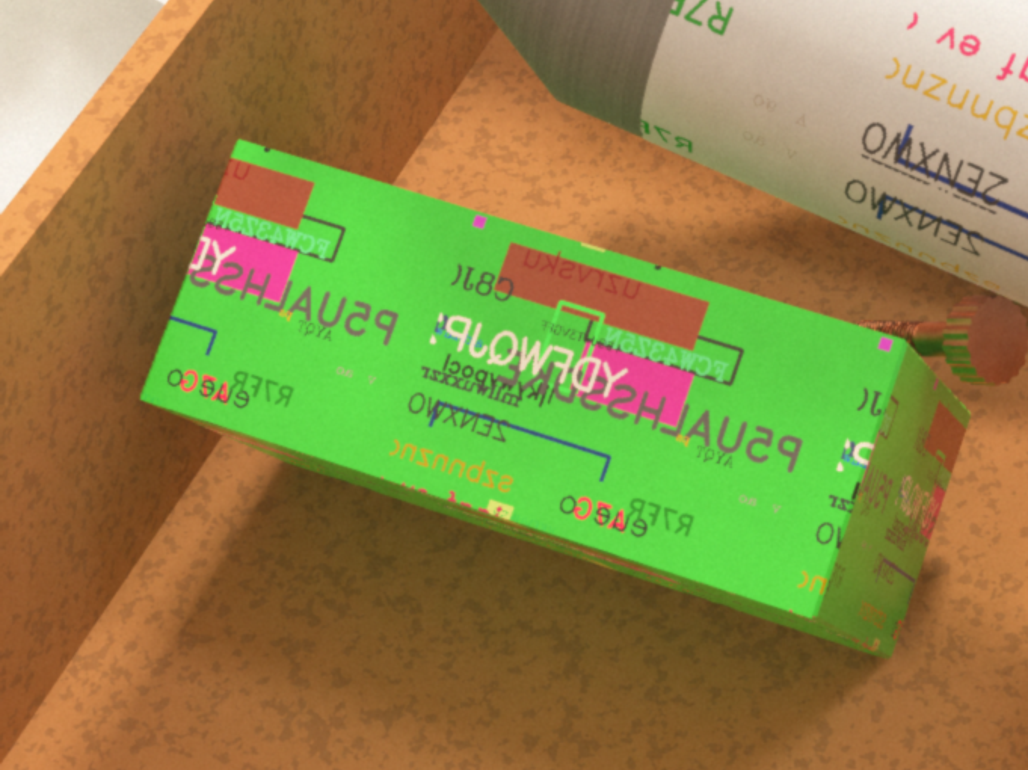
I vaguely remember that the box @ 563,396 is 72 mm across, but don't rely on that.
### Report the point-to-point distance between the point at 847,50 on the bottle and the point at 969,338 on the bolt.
69 mm

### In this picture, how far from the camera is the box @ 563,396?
651 mm

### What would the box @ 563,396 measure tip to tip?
175 mm

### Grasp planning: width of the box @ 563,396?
63 mm

